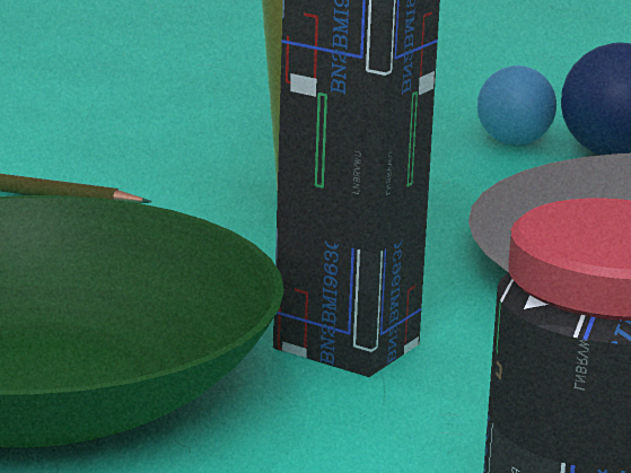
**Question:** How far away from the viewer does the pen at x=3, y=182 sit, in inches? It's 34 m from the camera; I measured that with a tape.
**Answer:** That 34 m doesn't fit this picture. I'd estimate 34.1 inches.

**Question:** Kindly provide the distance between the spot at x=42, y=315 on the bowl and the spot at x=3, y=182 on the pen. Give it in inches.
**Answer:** 6.2 inches

